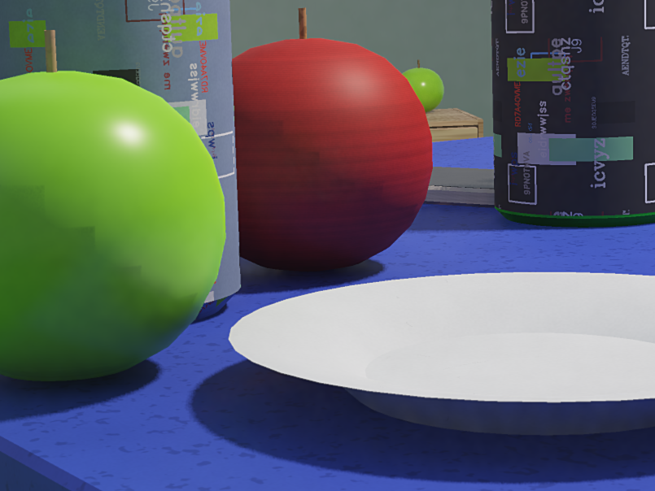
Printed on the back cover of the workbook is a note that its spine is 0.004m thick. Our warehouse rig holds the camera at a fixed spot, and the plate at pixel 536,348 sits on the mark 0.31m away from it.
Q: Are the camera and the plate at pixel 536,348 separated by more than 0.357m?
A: no
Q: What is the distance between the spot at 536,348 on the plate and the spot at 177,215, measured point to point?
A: 0.076m
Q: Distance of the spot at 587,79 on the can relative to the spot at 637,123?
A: I get 0.021m.
